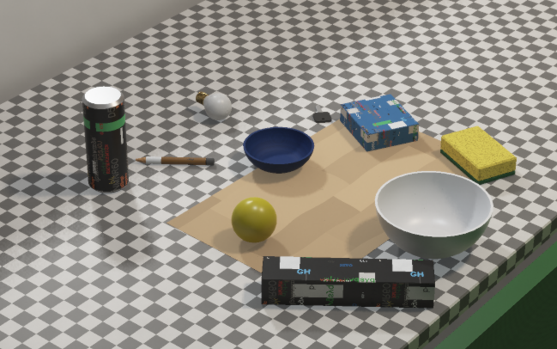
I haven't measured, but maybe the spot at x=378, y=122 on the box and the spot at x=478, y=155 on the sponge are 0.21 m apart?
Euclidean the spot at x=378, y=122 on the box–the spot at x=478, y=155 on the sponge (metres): 0.15
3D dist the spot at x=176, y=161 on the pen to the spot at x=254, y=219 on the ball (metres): 0.23
